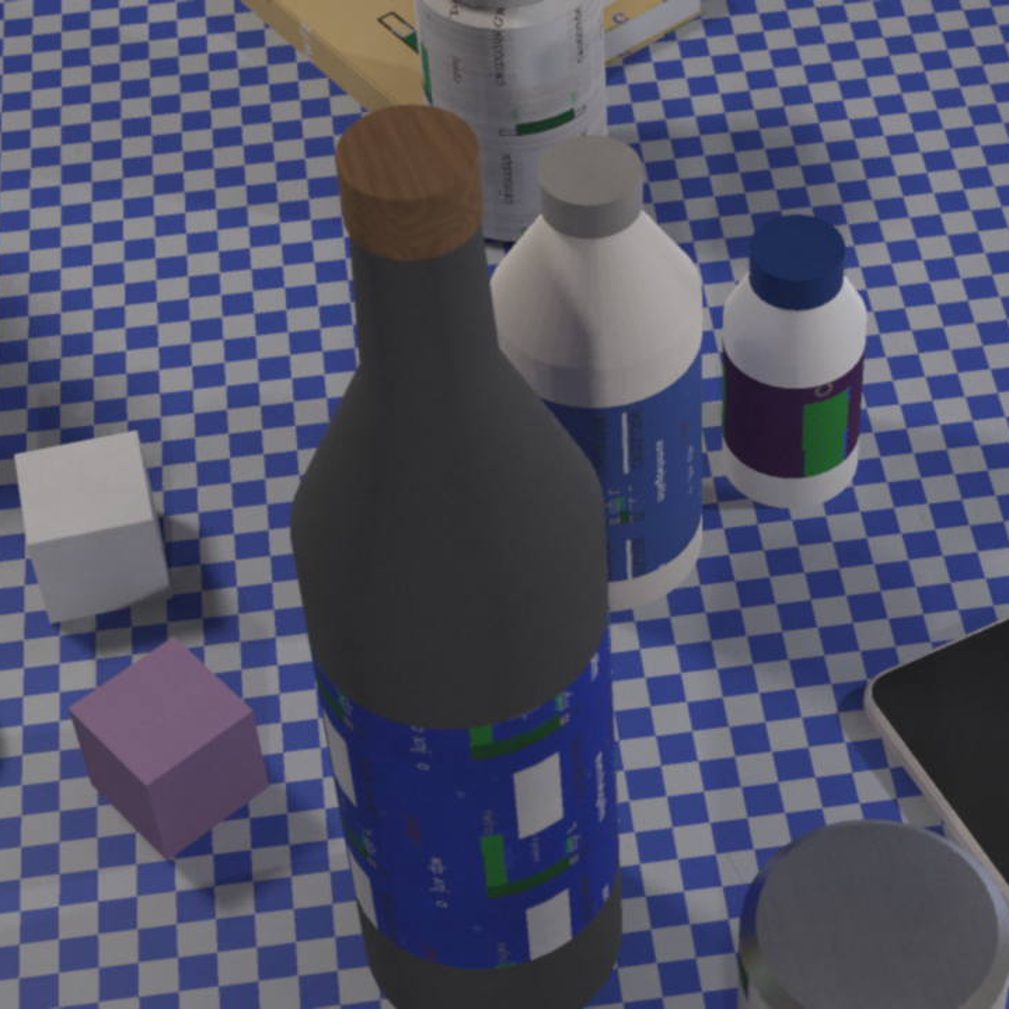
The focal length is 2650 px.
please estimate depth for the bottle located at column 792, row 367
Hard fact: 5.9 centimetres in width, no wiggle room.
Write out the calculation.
Physical span ≈ 5.9 cm (given)
Edges: (724, 359), (864, 363)
Span in the image = √((864 − 724)² + (363 − 359)²) = 140 px
Depth = focal length × physical span ÷ span in the image = 2650 × 5.9 ÷ 140 = 111.7 cm
